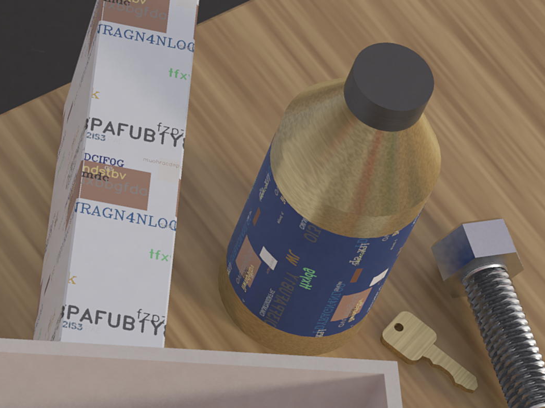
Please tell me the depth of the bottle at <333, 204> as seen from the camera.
about 98.3 cm

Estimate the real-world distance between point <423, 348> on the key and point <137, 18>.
about 17.7 cm

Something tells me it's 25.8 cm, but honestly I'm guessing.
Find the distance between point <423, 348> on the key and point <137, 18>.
about 17.7 cm

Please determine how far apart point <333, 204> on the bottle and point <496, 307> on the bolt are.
about 12 cm

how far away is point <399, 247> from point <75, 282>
about 13.6 cm

